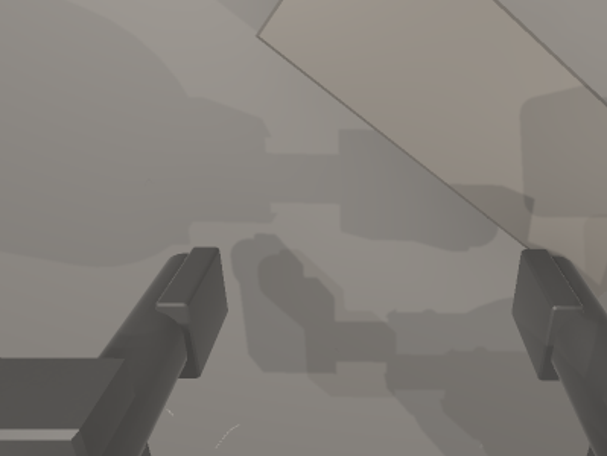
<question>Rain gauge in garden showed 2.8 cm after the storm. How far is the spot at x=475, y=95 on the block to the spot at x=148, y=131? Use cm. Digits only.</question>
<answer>9.8</answer>
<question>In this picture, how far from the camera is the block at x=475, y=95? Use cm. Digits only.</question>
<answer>10.7</answer>
